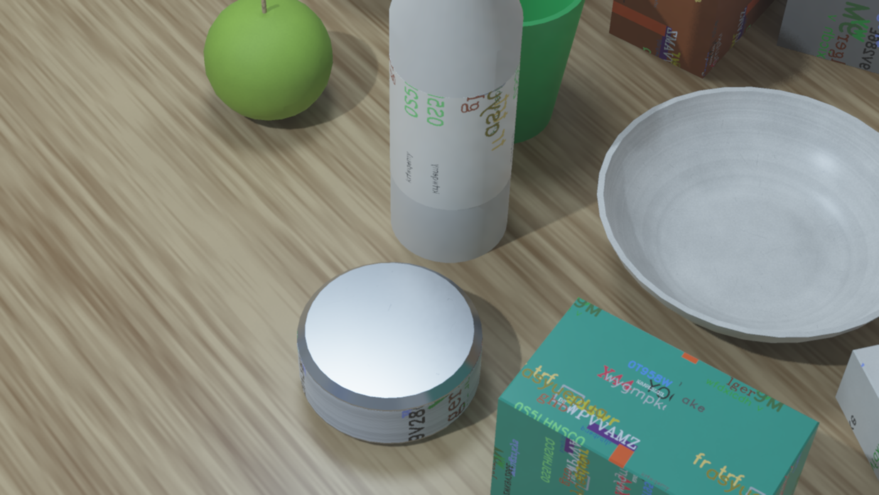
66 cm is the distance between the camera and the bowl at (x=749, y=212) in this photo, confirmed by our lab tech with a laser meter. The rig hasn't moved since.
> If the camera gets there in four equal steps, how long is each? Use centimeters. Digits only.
16.5
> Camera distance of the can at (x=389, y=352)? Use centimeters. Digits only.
57.7
